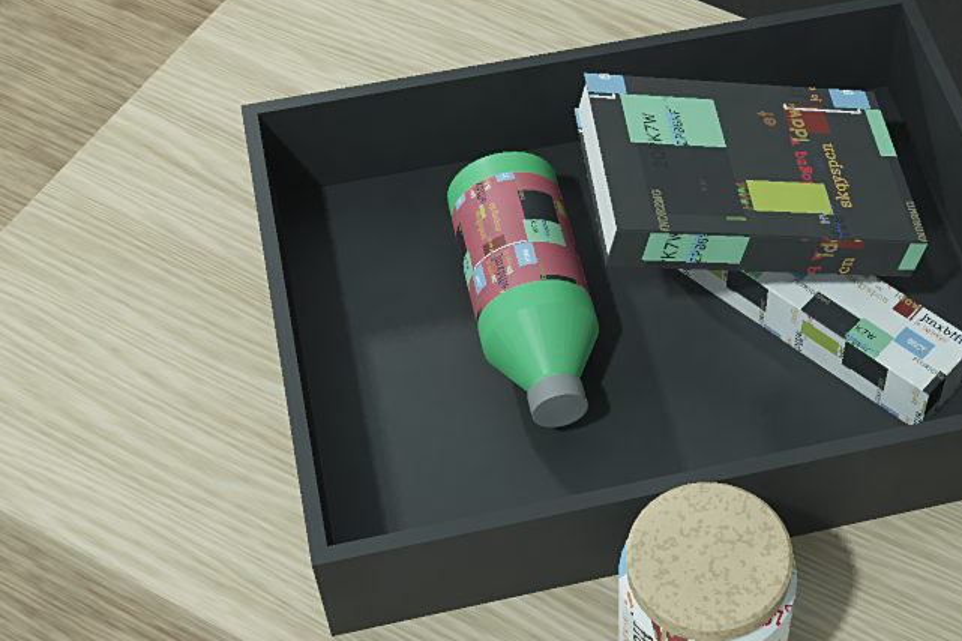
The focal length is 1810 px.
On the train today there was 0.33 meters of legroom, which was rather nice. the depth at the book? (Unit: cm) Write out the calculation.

True size ~ 17.4 cm
Edge pixels: (586, 169), (904, 180)
Size in the image = sqrt((904 - 586)**2 + (180 - 169)**2) = 318 px
Distance = focal length * true size / size in the image = 1810 * 17.4 / 318 = 99.0 cm
